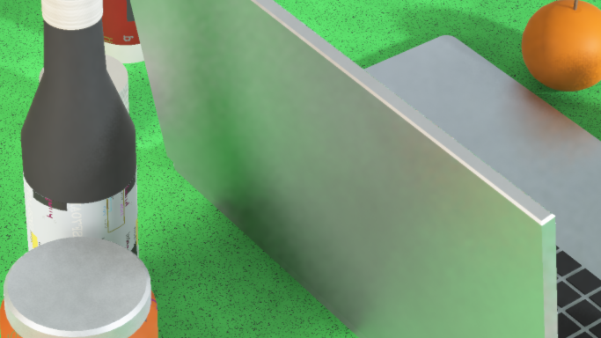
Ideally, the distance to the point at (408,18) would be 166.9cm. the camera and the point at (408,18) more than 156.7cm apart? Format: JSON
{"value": false}
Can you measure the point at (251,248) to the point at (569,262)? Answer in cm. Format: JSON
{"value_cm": 19}
